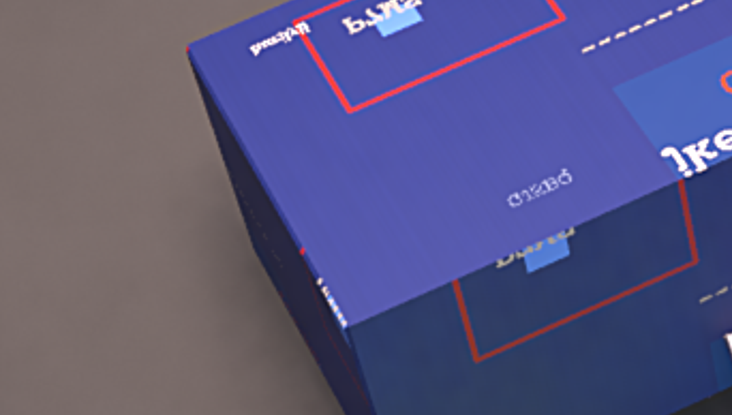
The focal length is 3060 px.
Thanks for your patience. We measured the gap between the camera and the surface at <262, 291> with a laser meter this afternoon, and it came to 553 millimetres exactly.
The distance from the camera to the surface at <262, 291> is 553 millimetres.
